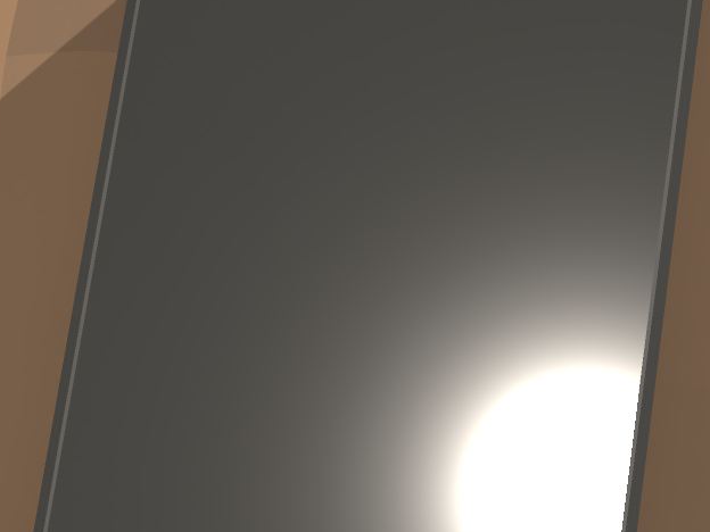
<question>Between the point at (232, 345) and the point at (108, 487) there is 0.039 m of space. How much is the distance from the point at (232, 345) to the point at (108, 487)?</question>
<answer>0.039 m</answer>
